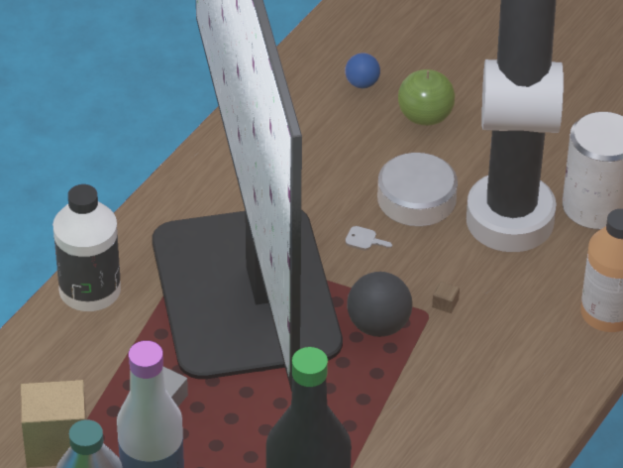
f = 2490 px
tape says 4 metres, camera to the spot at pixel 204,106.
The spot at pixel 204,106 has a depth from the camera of 4 metres.
